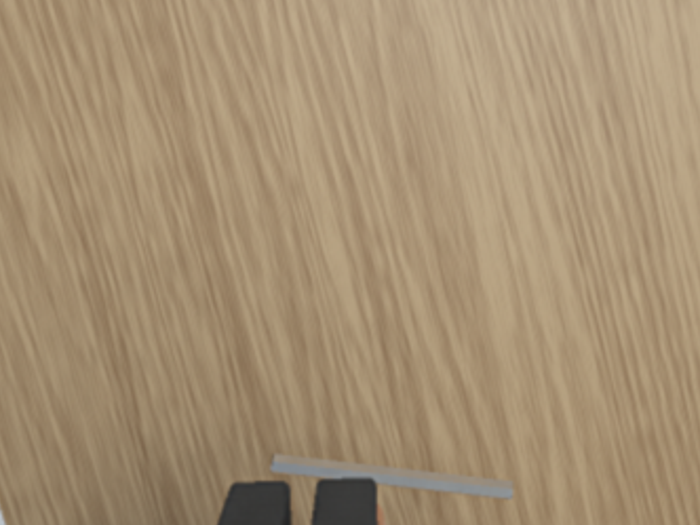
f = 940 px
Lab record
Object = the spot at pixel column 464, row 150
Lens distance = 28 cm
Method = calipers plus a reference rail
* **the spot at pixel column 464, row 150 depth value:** 28 cm.
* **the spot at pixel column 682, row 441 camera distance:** 29 cm.
